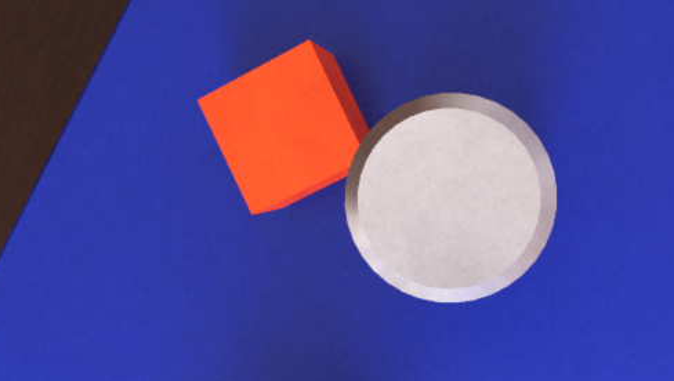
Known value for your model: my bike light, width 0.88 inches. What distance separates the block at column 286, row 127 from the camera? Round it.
12 inches or so.
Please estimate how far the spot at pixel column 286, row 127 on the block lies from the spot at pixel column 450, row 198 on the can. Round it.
The distance is about 4 inches.
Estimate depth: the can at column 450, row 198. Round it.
Its depth is about 9 inches.
